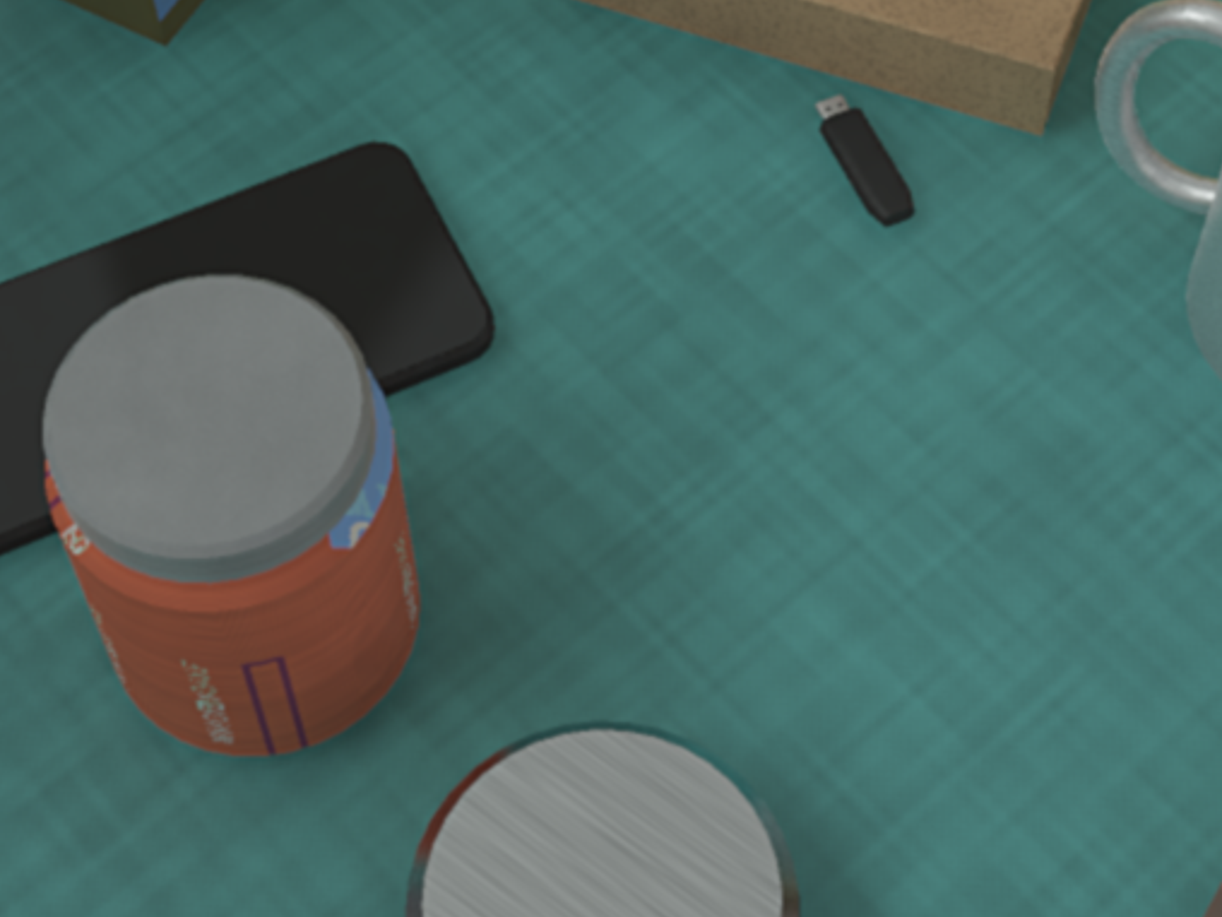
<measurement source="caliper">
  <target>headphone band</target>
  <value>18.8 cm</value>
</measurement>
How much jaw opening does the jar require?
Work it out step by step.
Depth ≈ 54.7 cm
Endpoints: (75, 568), (395, 462)
Apparent size = √((395 − 75)² + (568 − 462)²) = 337 px
Focal length ≈ 2570 px
Actual size = depth × apparent size ÷ focal length = 54.7 × 337 ÷ 2570 = 7.2 cm
